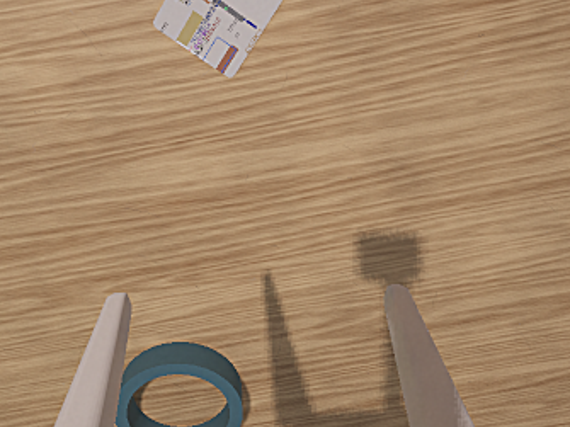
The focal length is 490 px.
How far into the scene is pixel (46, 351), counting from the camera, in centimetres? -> 35.1cm
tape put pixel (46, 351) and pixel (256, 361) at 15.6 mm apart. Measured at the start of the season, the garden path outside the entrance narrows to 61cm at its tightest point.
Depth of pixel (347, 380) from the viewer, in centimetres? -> 39.2cm
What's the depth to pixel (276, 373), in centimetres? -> 38.2cm
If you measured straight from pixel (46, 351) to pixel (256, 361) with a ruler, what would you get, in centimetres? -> I think there's been a mix-up: it looks like 15.6cm, not 15.6 mm.
